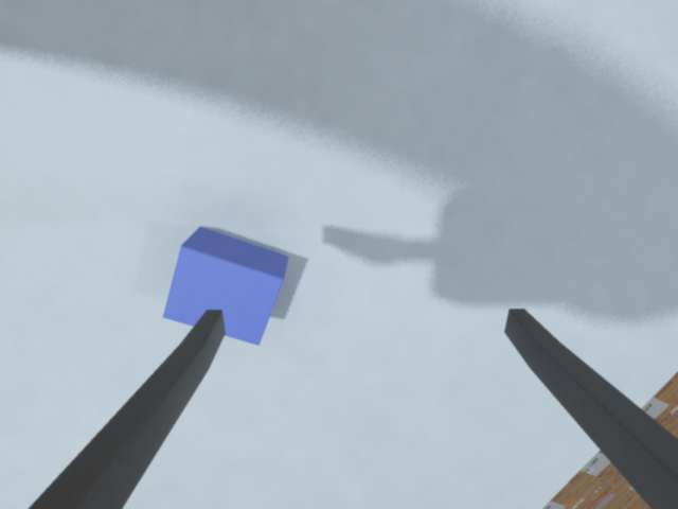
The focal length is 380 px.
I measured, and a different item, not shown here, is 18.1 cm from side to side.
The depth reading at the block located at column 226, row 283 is 19.9 cm.
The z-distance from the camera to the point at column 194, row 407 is 27 cm.
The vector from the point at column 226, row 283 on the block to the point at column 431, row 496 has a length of 26 cm.
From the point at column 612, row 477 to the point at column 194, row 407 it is 176 cm.
